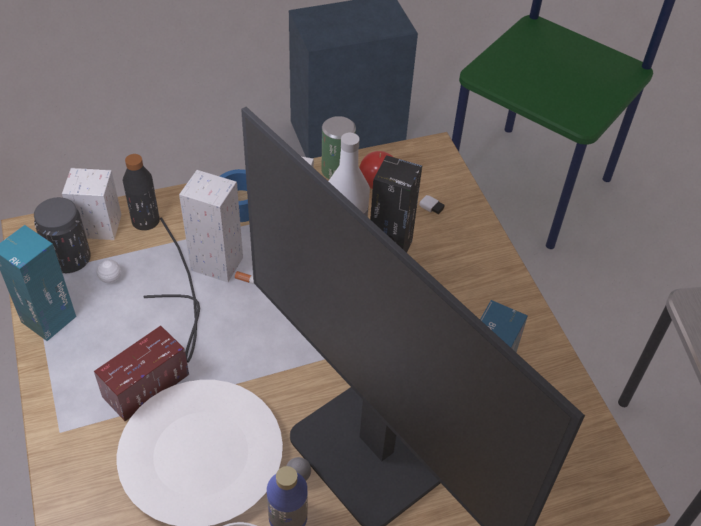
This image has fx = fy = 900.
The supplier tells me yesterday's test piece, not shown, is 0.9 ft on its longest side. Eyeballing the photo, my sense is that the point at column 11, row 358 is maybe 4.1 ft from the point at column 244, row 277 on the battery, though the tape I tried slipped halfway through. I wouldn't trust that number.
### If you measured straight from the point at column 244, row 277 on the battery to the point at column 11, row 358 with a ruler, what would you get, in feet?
Just about 3.6 ft.

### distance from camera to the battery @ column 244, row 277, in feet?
Around 5.4 ft.

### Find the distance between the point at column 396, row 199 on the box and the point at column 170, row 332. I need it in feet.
~1.5 ft

